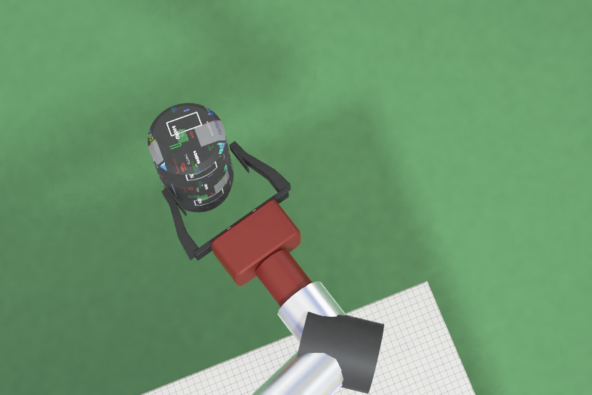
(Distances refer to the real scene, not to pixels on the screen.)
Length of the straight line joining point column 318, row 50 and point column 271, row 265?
40.1 inches.

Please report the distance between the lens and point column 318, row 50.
84.5 inches.

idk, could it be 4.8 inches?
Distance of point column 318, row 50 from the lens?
84.5 inches.

